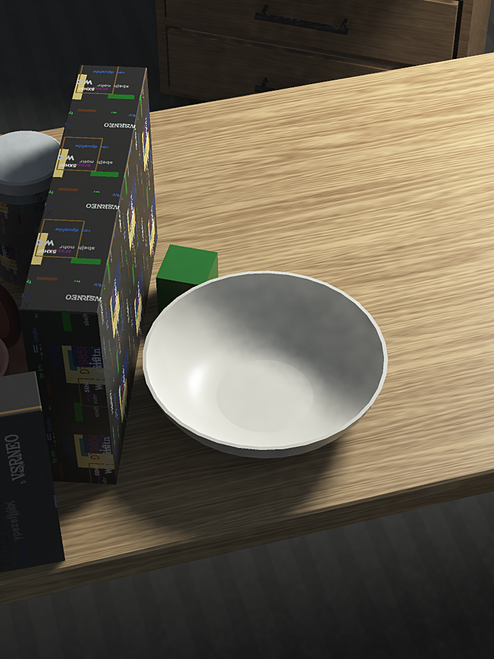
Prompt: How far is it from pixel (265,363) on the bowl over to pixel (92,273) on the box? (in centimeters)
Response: 24 cm

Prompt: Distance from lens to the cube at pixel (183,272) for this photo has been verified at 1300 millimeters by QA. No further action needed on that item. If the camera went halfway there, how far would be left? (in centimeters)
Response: 65 cm

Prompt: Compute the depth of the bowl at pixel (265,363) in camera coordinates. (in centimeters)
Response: 127.9 cm

